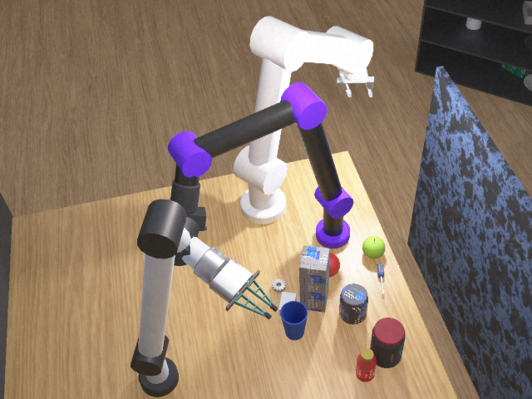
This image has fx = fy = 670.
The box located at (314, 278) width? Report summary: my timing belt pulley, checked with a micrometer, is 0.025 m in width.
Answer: Approx. 0.08 m.
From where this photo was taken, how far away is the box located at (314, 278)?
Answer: Approx. 1.71 m.
